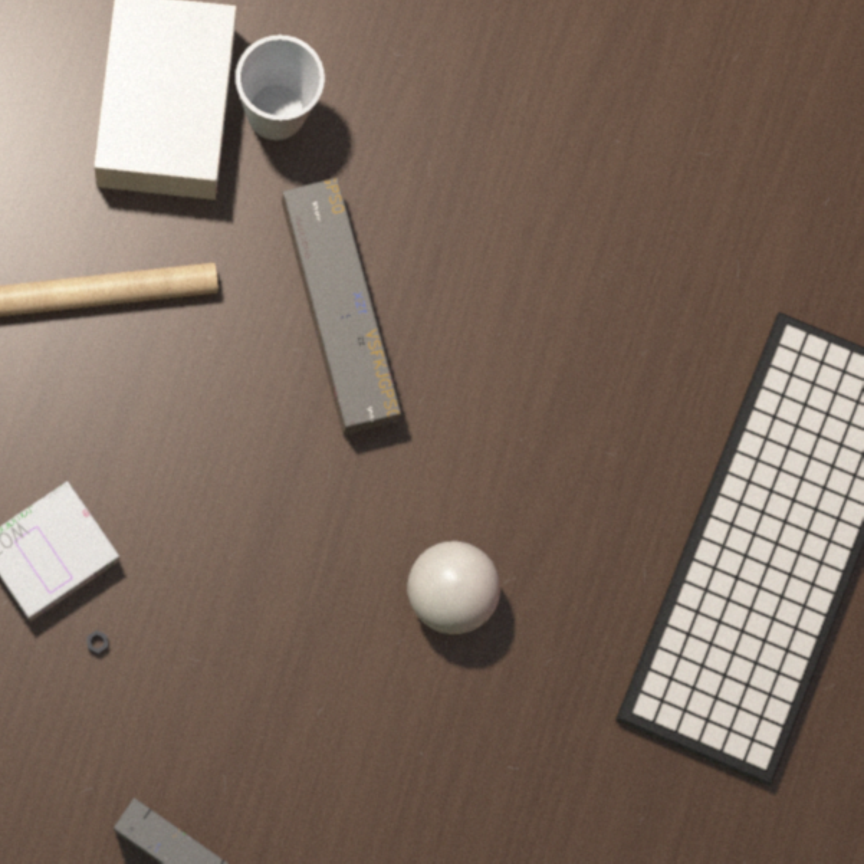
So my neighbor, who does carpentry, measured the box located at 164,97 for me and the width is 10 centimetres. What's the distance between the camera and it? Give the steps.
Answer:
Actual size = 10.0 cm, as given
Opposite edges: (104, 89), (224, 102)
Size in the image = √((224 - 104)² + (102 - 89)²) = 121 px
Focal length ≈ 2840 px
Distance = focal length · actual size / size in the image = 2840 · 10.0 / 121 = 234.7 cm
